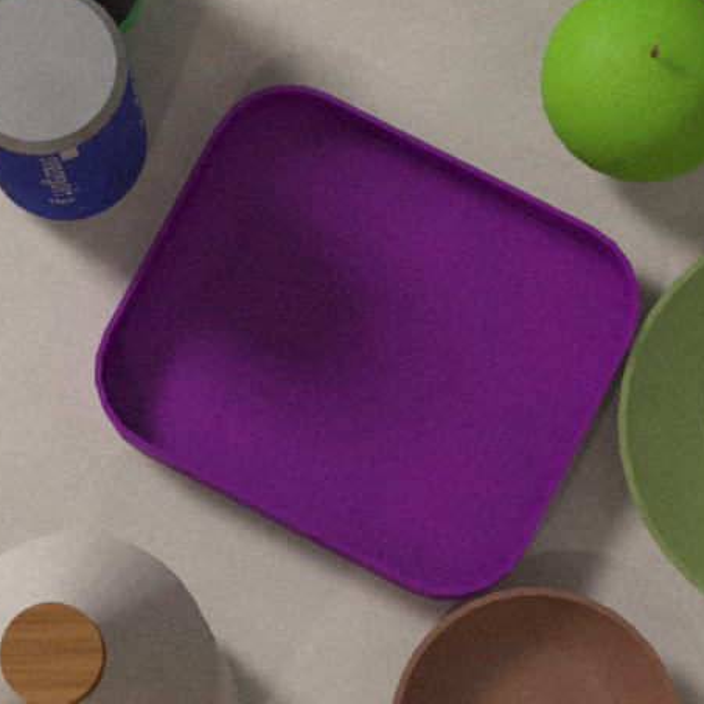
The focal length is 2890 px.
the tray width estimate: 19 cm
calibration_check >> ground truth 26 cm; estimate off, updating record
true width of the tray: 26 cm
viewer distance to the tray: 160.6 cm
